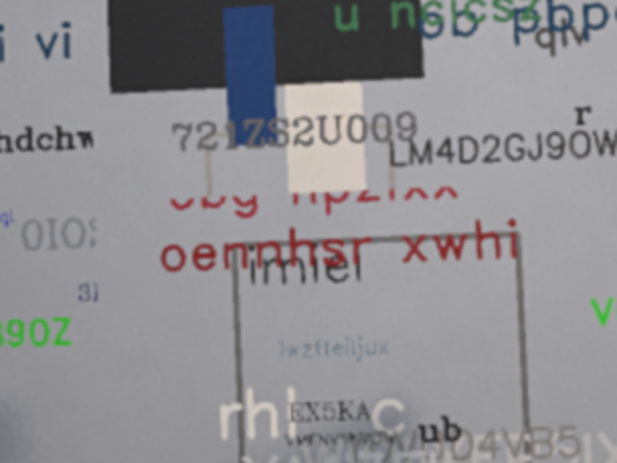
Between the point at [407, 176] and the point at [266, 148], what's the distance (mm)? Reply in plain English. Going straight from the point at [407, 176] to the point at [266, 148] covers 41 mm.
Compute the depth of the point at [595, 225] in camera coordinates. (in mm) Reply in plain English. The depth of the point at [595, 225] is 204 mm.
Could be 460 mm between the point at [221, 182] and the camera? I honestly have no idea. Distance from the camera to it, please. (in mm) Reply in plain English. The point at [221, 182] is at a depth of 226 mm.
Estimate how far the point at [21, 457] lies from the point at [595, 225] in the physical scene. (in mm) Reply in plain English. The vector from the point at [595, 225] to the point at [21, 457] has a length of 177 mm.
